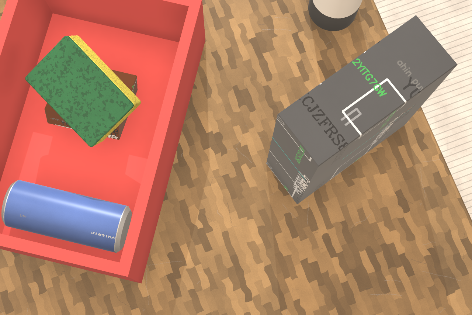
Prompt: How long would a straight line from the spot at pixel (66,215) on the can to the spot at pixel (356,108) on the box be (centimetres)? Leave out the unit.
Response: 33.9

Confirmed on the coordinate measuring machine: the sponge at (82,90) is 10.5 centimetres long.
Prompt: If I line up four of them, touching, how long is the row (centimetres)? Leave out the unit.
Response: 42

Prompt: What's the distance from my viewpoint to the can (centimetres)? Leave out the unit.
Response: 82.2

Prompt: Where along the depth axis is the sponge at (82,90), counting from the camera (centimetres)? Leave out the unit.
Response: 80.5

